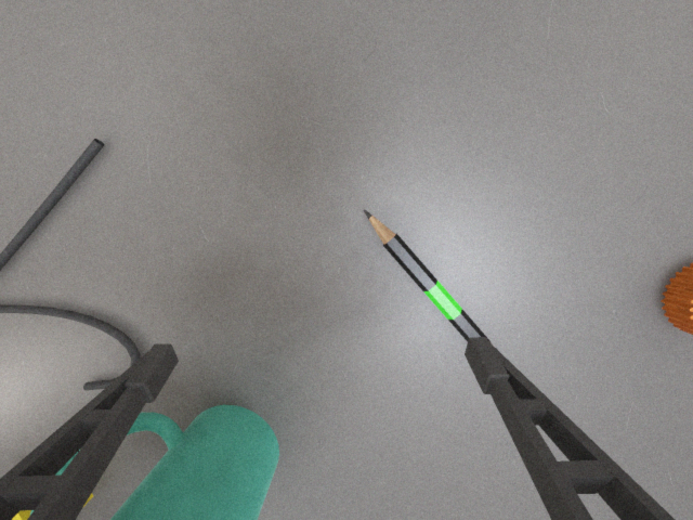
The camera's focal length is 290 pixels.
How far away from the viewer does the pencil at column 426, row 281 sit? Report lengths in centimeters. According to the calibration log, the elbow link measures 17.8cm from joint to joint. 17.2cm
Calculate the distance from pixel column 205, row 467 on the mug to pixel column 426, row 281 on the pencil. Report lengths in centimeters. 16cm
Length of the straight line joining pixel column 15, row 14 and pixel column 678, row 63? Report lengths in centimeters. 37.7cm
